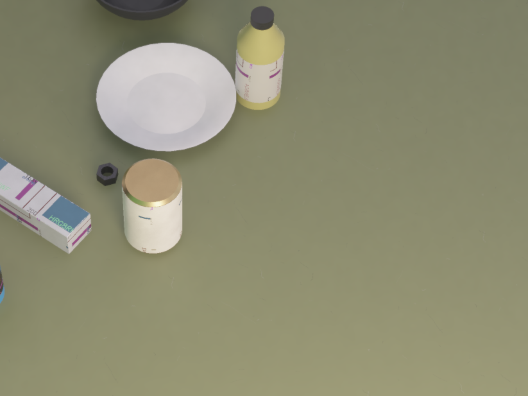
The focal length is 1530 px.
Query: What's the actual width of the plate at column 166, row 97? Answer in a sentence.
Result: The physical width of the plate at column 166, row 97 comes out to 0.6 ft.
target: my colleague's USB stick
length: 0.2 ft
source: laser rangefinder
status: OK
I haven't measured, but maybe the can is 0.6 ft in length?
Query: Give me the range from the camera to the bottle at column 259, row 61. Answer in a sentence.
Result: The range from the camera to the bottle at column 259, row 61 is 6.5 ft.
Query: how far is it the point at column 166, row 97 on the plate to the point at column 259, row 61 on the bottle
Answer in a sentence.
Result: The vector from the point at column 166, row 97 on the plate to the point at column 259, row 61 on the bottle has a length of 0.5 ft.
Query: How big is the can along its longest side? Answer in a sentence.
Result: The true length of the can, not its pixel size, is 0.4 ft.
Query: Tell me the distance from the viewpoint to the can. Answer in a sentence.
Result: Seen from the camera, the can lies at a depth of 6.1 ft.
